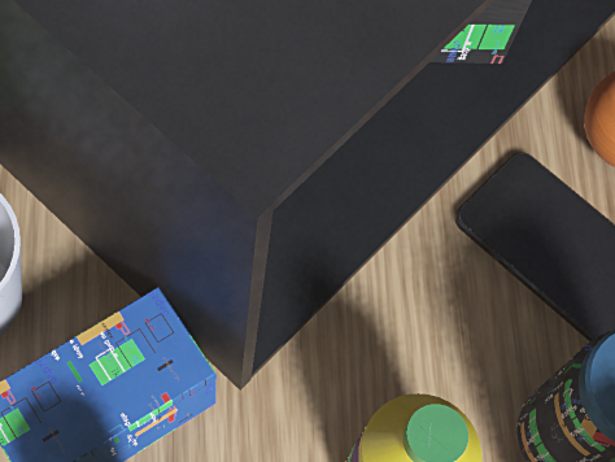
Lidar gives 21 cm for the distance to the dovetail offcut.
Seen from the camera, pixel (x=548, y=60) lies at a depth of 77 cm.
